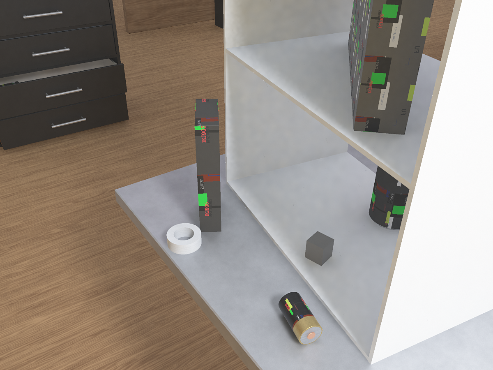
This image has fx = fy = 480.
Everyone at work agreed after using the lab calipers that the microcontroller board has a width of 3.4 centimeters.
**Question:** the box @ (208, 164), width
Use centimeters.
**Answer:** 3.4

